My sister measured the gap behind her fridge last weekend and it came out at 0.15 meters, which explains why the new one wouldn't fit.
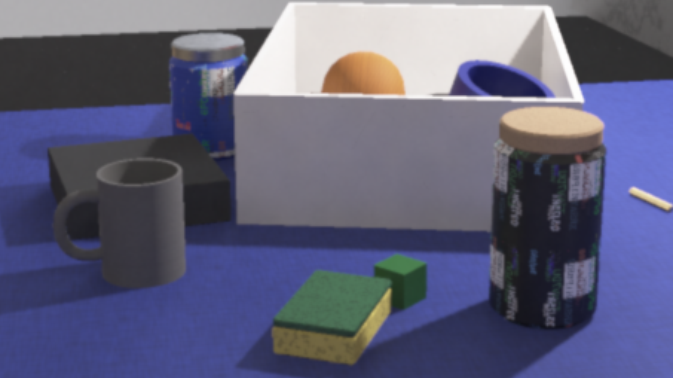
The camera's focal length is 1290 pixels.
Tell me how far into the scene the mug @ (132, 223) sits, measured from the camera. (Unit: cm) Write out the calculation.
True size ≈ 10.0 cm
Edge pixels: (53, 227), (183, 222)
Size in pixels = √((183 − 53)² + (227 − 222)²) = 130 px
Distance = focal length × true size / size in pixels = 1290 × 10.0 / 130 = 99.2 cm
